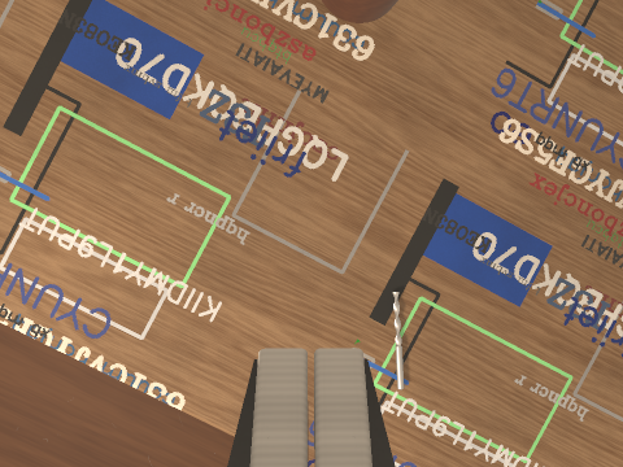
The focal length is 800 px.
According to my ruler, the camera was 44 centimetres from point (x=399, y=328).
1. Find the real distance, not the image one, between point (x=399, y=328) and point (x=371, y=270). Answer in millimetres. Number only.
36
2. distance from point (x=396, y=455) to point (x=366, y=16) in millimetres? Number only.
241
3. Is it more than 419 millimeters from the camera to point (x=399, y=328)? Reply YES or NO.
YES
